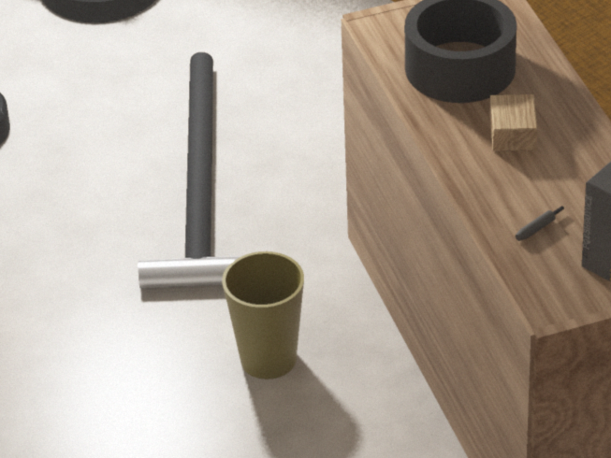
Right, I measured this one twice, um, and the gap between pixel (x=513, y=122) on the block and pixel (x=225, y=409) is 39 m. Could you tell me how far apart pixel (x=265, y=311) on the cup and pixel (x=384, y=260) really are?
Around 15 cm.
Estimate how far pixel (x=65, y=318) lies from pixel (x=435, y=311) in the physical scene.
Around 38 cm.
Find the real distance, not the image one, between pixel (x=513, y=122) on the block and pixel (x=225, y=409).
I think there's been a mix-up: it looks like 39 cm, not 39 m.
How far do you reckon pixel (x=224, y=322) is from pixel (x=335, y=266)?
Around 13 cm.
